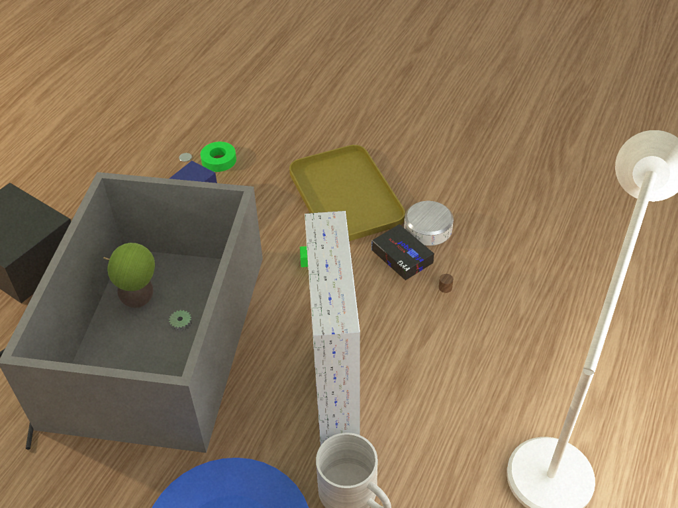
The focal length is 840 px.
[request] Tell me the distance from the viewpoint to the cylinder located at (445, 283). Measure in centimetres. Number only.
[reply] 138
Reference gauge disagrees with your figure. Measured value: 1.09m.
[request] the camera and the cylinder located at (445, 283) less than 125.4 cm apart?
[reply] yes
